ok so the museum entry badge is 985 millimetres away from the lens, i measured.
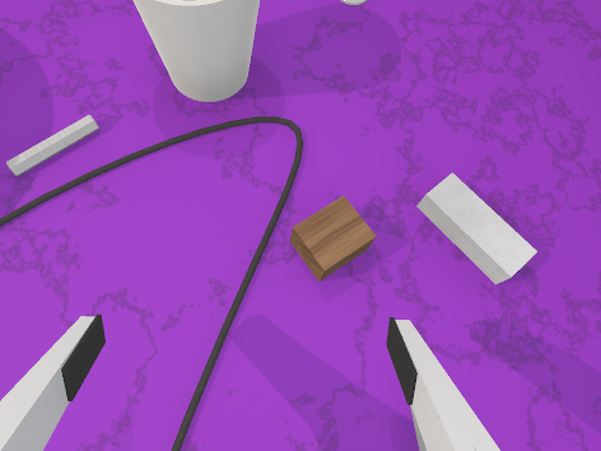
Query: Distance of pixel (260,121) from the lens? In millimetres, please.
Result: Pixel (260,121) is at a depth of 252 millimetres.
